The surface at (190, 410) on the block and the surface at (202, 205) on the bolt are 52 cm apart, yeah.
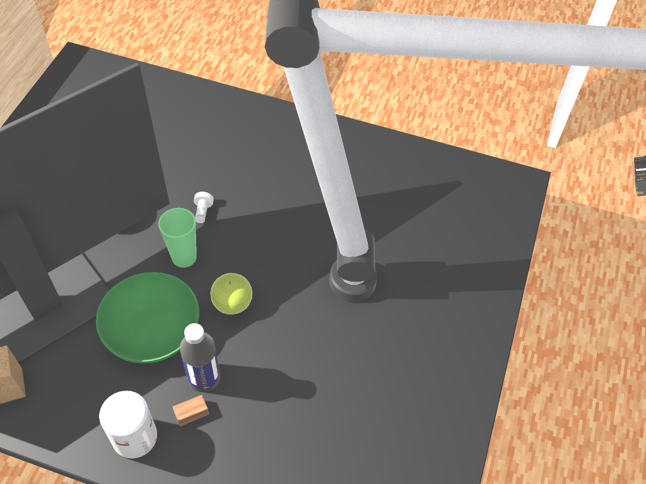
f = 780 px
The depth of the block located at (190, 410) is 159 cm.
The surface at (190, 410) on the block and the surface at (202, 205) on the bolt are 52 cm apart.
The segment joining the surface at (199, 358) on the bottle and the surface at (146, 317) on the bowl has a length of 27 cm.
